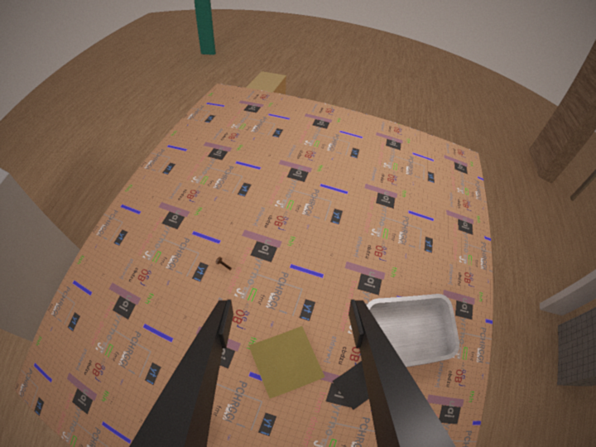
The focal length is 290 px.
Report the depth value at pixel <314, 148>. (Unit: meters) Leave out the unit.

0.67

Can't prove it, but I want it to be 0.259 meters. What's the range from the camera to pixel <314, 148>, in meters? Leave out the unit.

0.67

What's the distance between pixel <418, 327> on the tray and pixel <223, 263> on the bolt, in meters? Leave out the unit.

0.36

